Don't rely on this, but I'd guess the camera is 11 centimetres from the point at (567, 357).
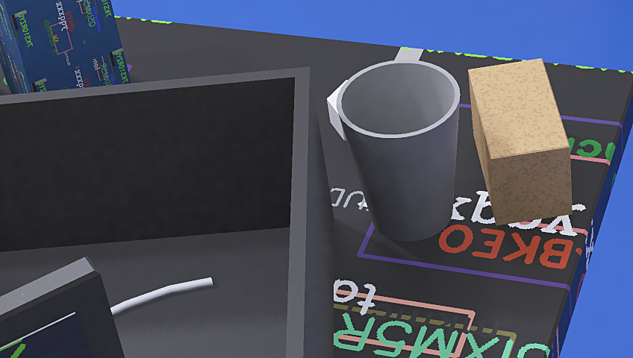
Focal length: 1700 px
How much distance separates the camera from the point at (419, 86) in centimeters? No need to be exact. approximately 103 centimetres
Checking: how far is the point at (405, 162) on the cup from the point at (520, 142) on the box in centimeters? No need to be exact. approximately 7 centimetres
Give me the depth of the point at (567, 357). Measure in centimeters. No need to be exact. approximately 206 centimetres
